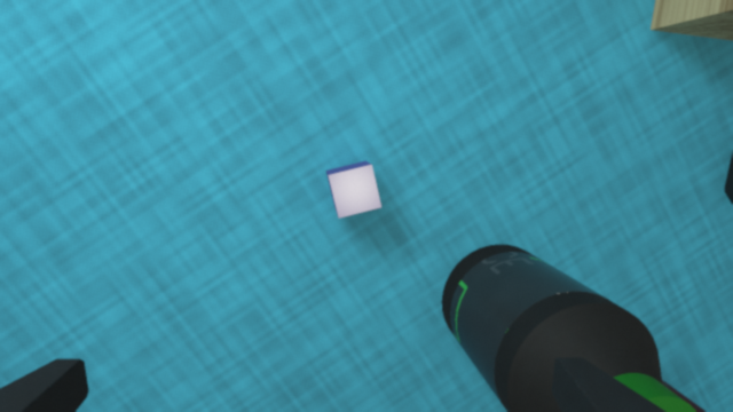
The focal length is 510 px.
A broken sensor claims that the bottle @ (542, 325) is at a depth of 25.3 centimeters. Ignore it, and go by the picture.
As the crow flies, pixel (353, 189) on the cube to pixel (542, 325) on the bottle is 9.3 centimeters.
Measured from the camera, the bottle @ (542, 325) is 17.1 centimeters away.
